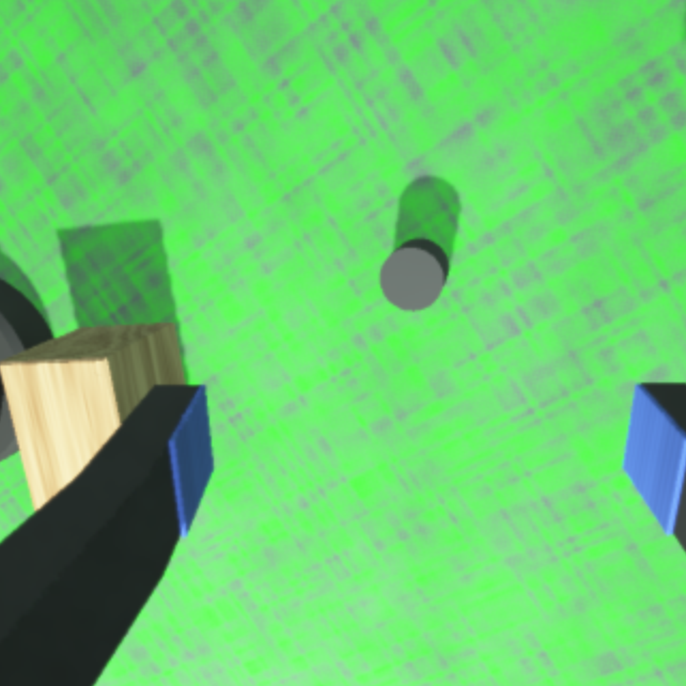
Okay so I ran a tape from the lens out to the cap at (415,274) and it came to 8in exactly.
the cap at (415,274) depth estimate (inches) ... 8
